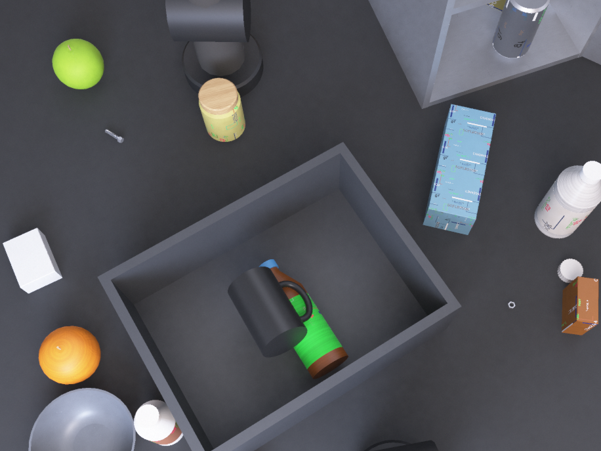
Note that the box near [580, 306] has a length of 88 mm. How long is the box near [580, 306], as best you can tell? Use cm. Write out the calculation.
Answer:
Physical span = 8.8 cm (given)
There's nothing to calculate: the length is 8.8 cm.
